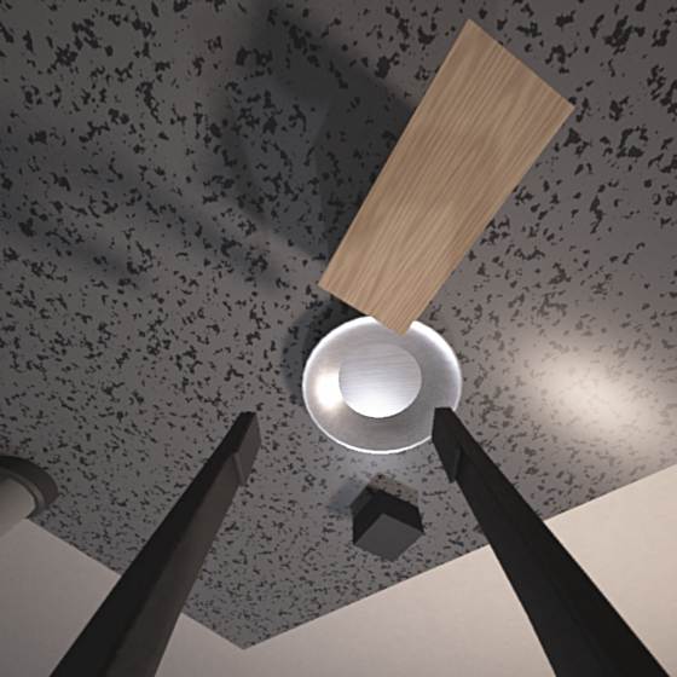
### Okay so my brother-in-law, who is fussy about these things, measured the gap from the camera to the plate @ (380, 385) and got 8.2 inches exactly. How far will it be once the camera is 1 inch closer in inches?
7.2

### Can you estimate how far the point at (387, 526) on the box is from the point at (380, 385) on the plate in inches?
5.1

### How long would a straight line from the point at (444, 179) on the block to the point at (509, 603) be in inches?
64.5

